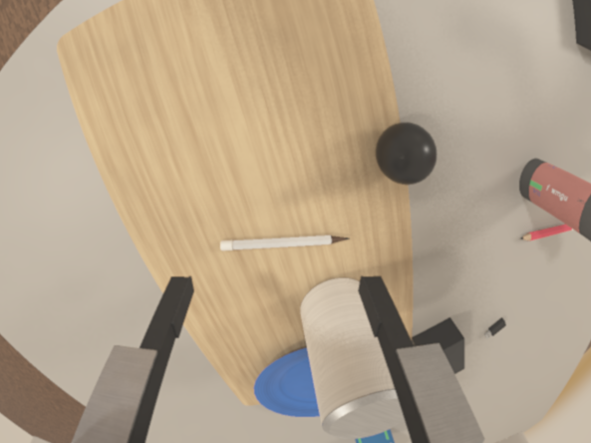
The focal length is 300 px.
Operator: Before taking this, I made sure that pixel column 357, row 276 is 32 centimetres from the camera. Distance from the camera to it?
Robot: 32 centimetres
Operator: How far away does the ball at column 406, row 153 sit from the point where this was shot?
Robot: 21 centimetres
